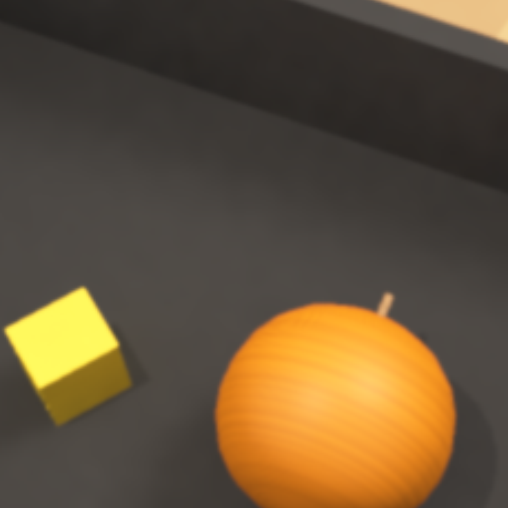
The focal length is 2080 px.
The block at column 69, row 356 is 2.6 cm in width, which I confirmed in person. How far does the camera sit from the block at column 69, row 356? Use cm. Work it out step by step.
Real size = 2.6 cm, as given
Edge pixels: (30, 378), (110, 335)
Size in pixels = √((110 − 30)² + (378 − 335)²) = 91 px
Depth = focal length × real size ÷ size in pixels = 2080 × 2.6 ÷ 91 = 59.4 cm
